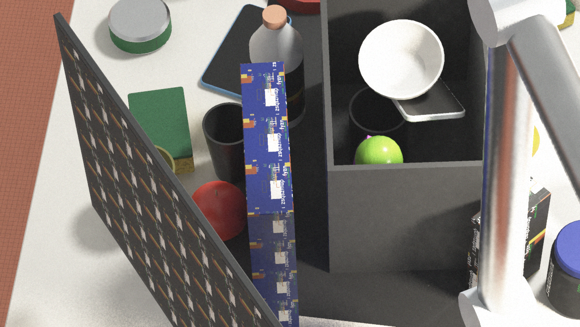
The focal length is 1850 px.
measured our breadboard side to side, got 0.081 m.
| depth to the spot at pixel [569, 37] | 2.5 m |
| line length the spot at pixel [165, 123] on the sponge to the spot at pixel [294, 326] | 0.3 m |
